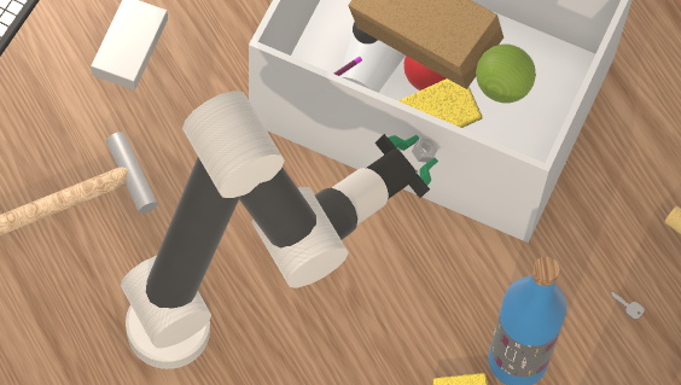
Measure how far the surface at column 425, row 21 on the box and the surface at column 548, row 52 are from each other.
Around 0.9 feet.
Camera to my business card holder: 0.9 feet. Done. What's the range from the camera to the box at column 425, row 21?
Around 9.5 feet.
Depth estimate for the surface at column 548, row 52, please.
Around 10.2 feet.
